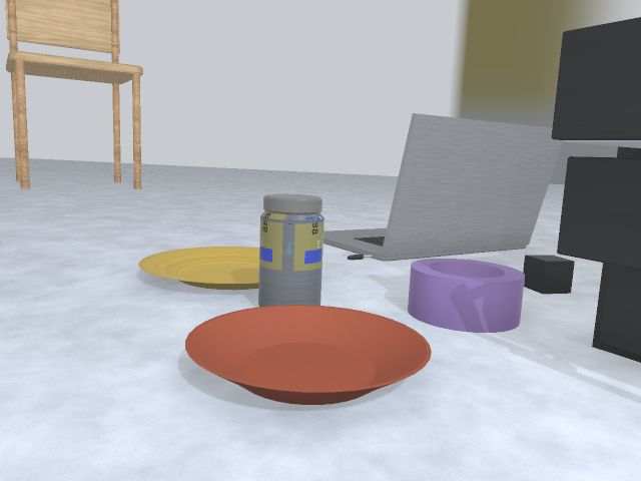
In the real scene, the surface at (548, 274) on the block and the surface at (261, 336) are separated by 389mm, point to point.
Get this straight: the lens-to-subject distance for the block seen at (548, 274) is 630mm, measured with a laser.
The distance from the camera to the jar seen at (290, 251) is 484mm.
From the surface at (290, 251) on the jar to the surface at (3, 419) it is 259mm.
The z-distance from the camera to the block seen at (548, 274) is 630mm.
